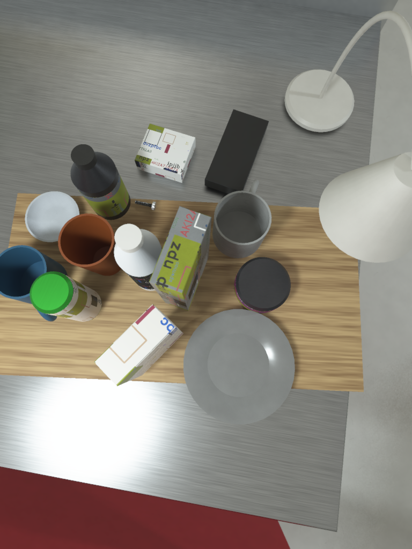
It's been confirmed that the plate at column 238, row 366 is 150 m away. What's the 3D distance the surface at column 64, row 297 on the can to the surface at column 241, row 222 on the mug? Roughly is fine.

0.3 m

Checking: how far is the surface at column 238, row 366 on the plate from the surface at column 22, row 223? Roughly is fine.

0.43 m

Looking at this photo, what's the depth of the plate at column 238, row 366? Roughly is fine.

Roughly 0.54 m. The 150 m figure must have the wrong number or unit.

